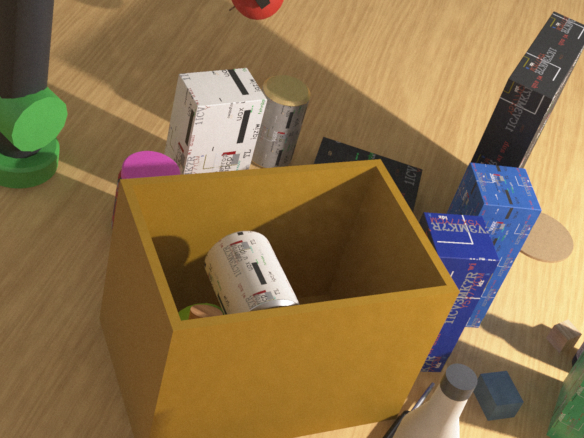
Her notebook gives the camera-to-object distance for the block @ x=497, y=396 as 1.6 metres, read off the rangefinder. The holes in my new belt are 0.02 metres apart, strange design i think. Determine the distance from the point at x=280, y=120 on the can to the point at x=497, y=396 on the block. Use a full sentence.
Going straight from the point at x=280, y=120 on the can to the point at x=497, y=396 on the block covers 0.614 metres.
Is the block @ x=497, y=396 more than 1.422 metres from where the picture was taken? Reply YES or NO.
YES.
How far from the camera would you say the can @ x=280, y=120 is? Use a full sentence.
The range from the camera to the can @ x=280, y=120 is 1.844 metres.
